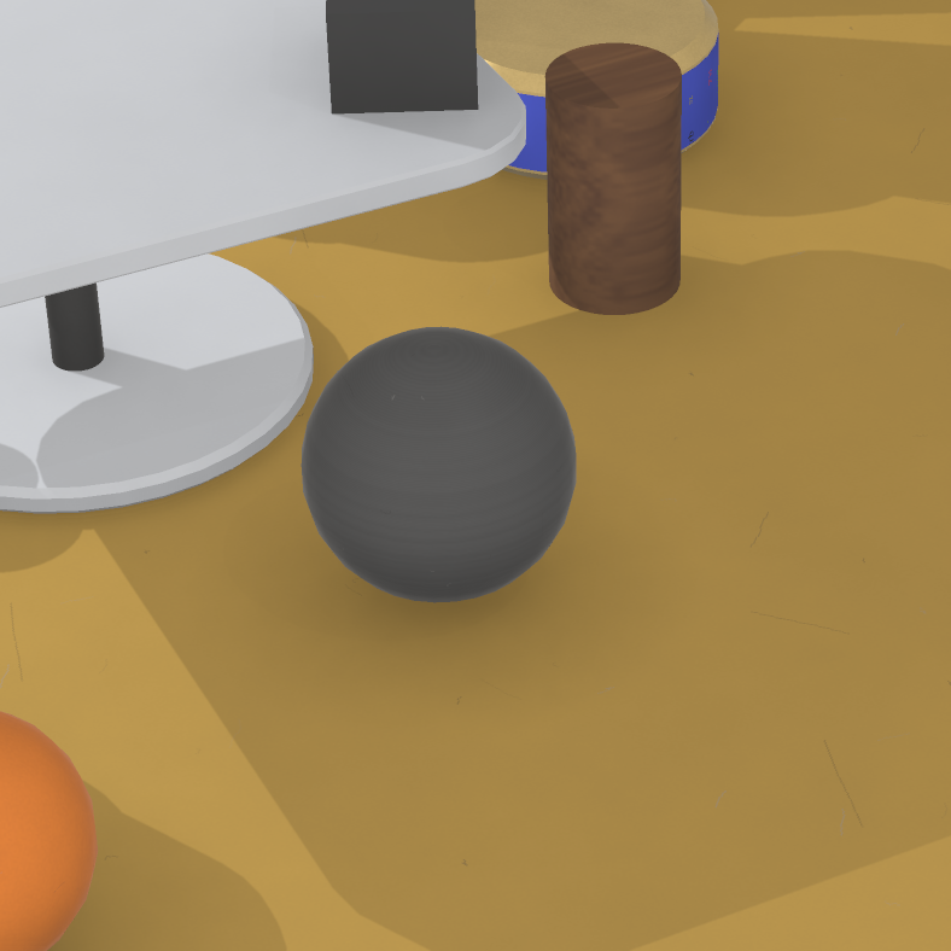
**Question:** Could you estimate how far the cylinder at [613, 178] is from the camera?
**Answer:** 93.5 cm

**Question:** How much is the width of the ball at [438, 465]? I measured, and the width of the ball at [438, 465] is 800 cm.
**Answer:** Roughly 6.6 cm. The 800 cm figure must have the wrong number or unit.

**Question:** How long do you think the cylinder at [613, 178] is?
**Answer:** 7.5 cm

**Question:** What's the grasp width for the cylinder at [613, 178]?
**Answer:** 3.6 cm

